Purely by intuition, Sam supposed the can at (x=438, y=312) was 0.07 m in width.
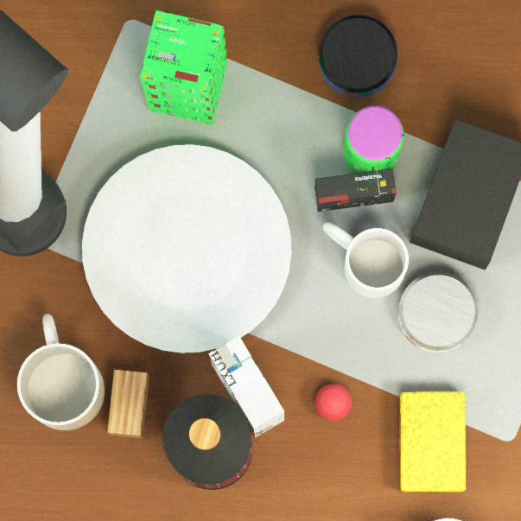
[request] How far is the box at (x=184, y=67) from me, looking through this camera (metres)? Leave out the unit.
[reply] 3.04
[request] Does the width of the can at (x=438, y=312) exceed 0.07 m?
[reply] Yes
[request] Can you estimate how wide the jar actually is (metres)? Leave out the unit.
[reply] 0.06
